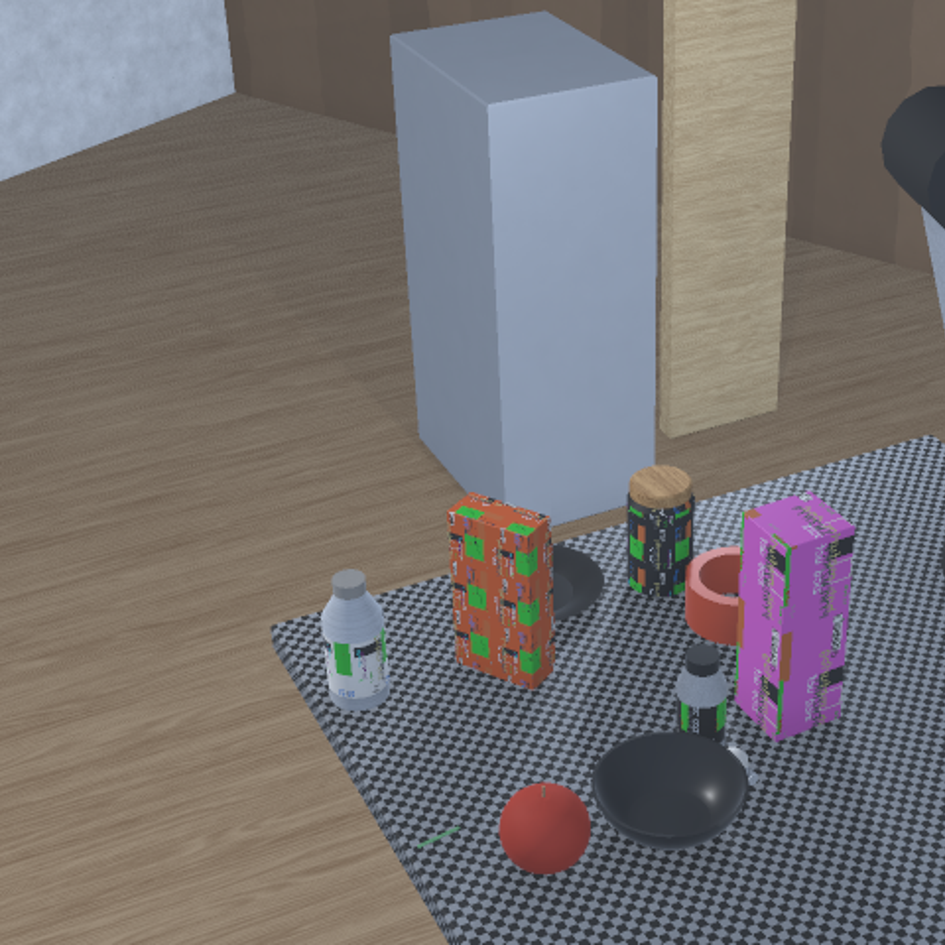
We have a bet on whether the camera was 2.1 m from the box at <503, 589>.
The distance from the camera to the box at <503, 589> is 1.59 m.
